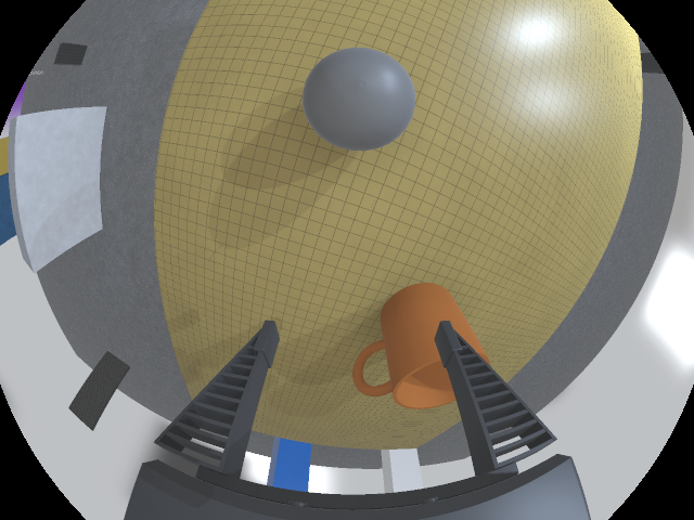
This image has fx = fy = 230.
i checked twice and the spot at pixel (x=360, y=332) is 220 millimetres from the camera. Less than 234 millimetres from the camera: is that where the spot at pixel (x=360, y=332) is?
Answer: yes
